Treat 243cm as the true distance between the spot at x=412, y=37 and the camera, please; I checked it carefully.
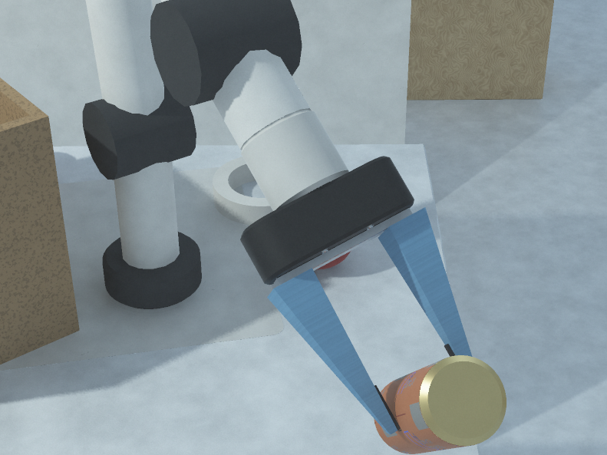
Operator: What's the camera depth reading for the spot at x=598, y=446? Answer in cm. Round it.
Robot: 162
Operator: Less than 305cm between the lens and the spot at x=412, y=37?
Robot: yes
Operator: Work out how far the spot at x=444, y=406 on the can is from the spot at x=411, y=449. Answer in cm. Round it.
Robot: 7
